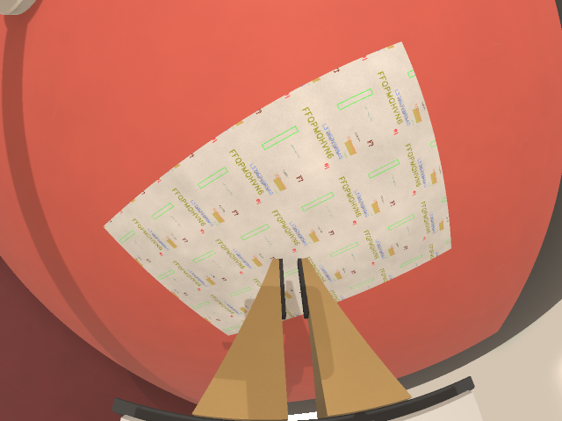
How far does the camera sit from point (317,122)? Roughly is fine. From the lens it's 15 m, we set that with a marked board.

Roughly 15 centimeters. The 15 m figure must have the wrong number or unit.

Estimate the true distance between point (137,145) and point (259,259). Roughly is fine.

14 centimeters.

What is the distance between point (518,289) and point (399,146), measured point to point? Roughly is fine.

45 centimeters.

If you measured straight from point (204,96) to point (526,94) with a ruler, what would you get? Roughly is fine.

28 centimeters.

